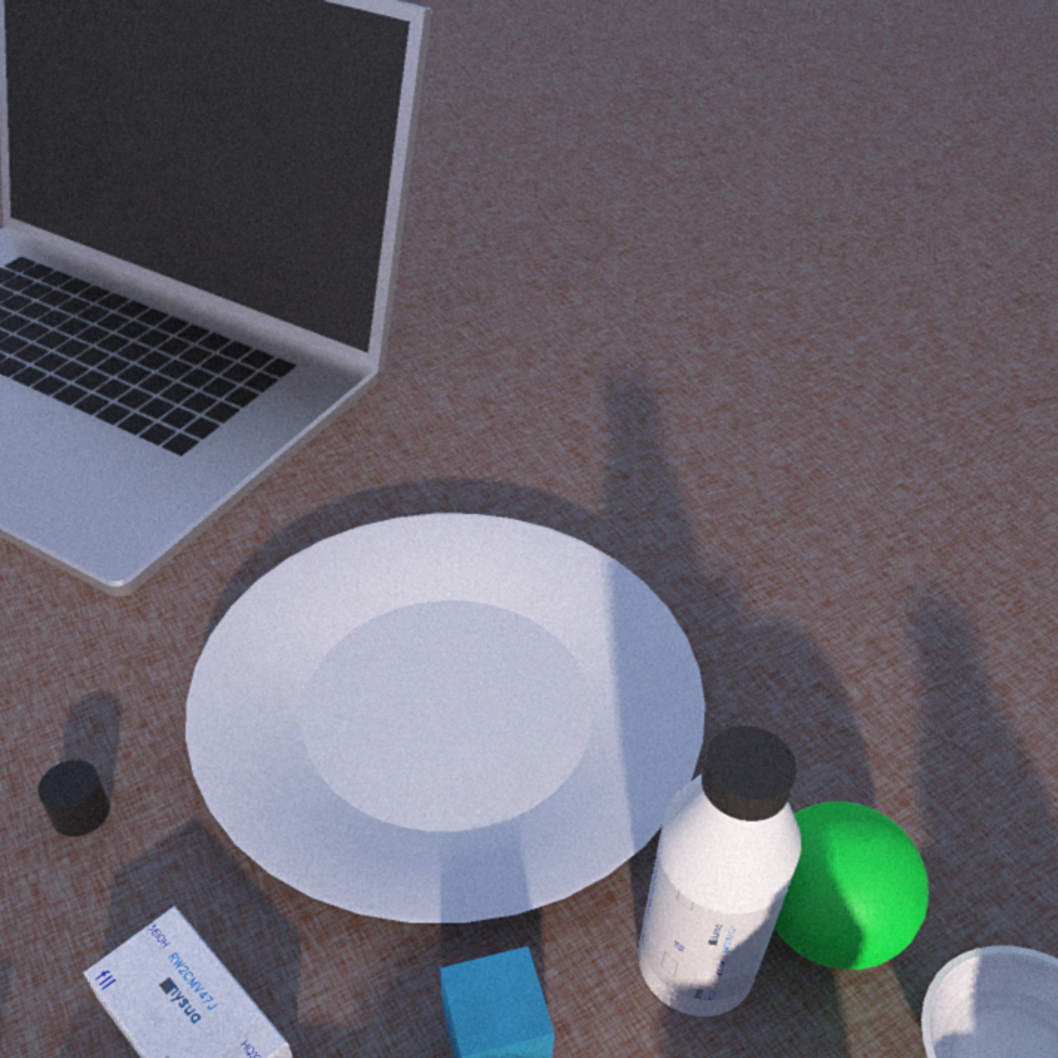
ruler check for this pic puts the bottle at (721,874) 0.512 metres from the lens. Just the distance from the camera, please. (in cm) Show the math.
Distance from the camera = 51.2 cm (your figure)
Answer: 51.2 cm
